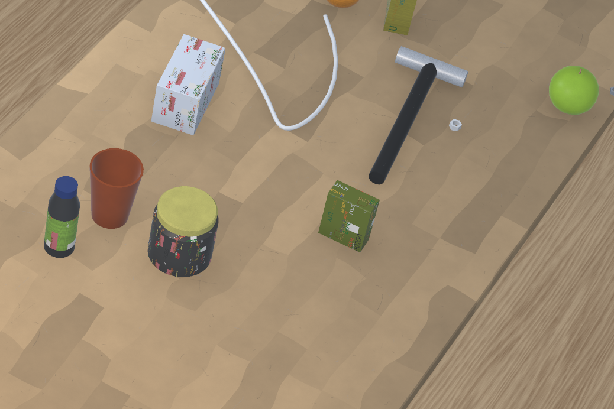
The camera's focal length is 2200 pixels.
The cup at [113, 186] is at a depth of 2.97 m.
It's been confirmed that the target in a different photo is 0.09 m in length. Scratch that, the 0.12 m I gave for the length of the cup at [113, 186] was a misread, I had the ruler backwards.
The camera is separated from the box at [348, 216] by 3.06 m.
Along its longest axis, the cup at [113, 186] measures 0.11 m.
